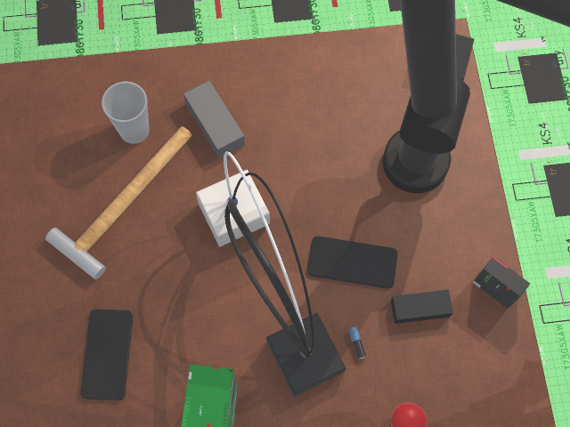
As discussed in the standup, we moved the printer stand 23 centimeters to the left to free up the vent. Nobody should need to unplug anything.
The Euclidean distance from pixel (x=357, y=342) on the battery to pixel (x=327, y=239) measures 18 centimeters.
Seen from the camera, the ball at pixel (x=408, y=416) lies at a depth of 134 centimeters.
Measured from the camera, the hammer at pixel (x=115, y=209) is 148 centimeters away.
